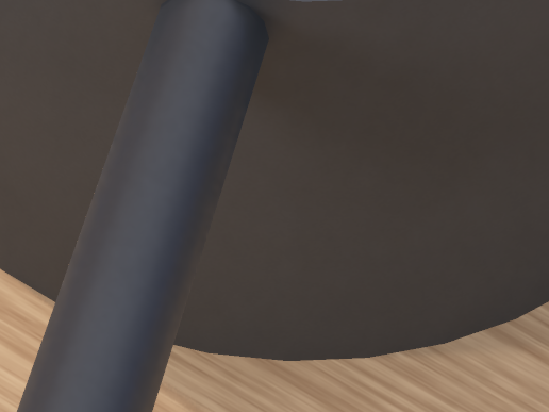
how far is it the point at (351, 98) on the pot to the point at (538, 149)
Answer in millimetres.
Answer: 50
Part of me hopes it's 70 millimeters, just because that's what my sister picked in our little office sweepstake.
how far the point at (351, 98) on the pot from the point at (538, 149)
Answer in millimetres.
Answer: 50
